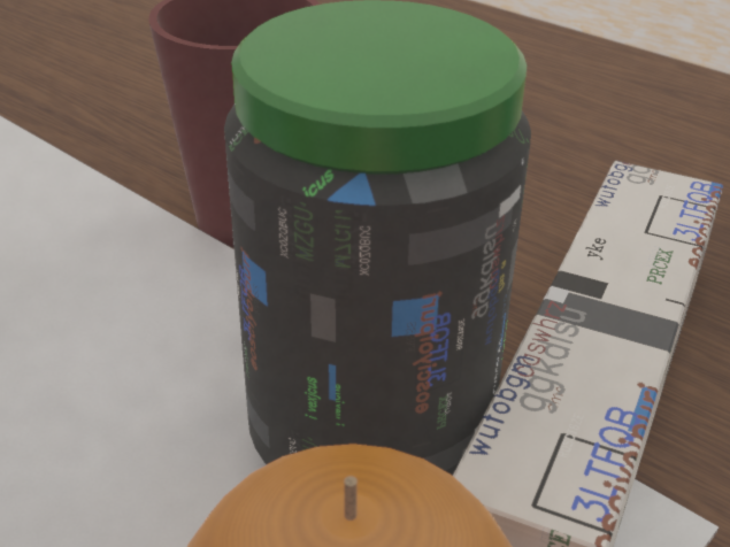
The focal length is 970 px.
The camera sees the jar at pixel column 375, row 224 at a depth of 223 millimeters.
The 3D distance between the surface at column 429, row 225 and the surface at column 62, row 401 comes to 161 millimeters.
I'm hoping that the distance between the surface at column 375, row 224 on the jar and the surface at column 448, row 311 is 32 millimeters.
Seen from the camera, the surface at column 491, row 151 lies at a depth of 231 millimeters.
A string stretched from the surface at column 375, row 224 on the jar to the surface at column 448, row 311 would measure 35 millimeters.
